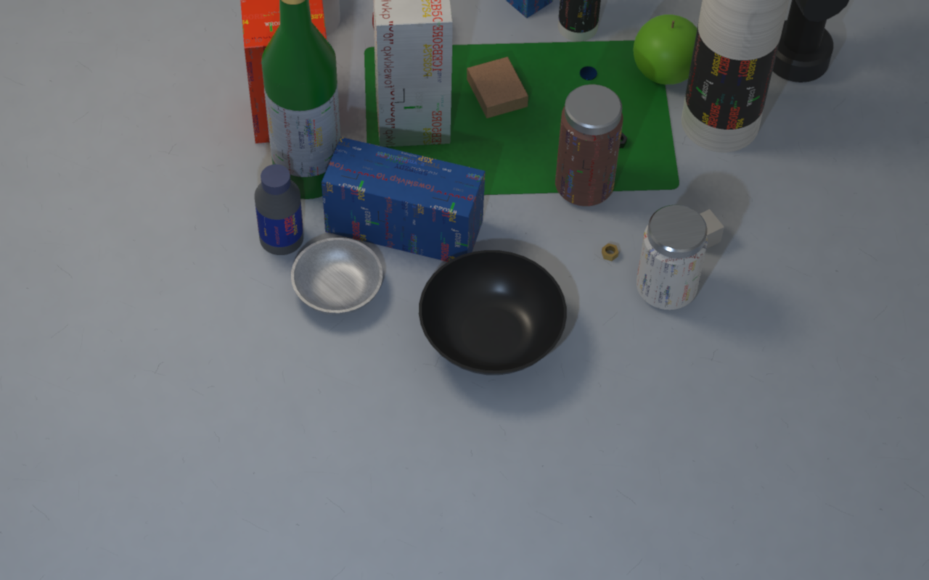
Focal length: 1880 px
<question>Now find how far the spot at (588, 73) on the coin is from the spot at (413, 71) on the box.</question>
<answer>Looks like 0.26 m.</answer>
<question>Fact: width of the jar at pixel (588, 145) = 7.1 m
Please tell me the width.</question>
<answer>Roughly 0.06 m. The 7.1 m figure must have the wrong number or unit.</answer>
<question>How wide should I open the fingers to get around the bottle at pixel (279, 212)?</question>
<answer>roughly 0.05 m</answer>
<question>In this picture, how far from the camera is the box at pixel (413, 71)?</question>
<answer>It's about 1.99 m away.</answer>
